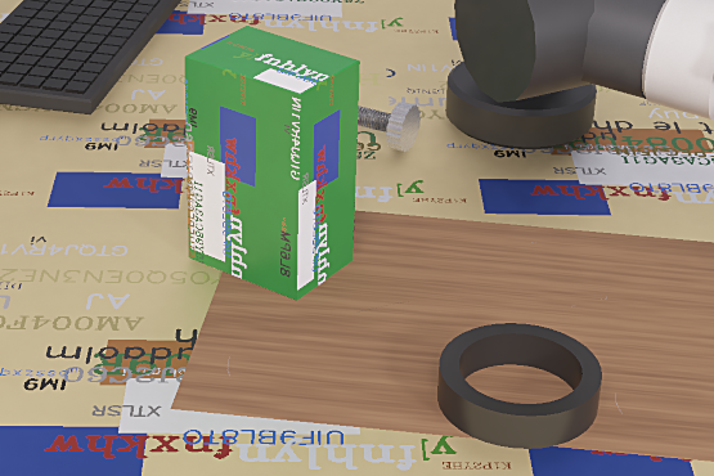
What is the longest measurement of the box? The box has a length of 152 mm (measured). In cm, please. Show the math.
Actual span = 15.2 cm (as stated)
Answer: 15.2 cm
